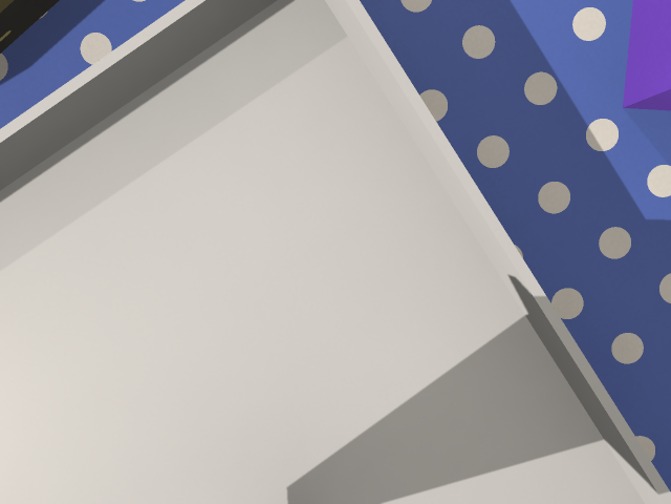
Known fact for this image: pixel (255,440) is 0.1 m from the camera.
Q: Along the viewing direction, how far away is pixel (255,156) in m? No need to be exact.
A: roughly 0.1 m
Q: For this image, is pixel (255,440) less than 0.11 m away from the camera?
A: yes
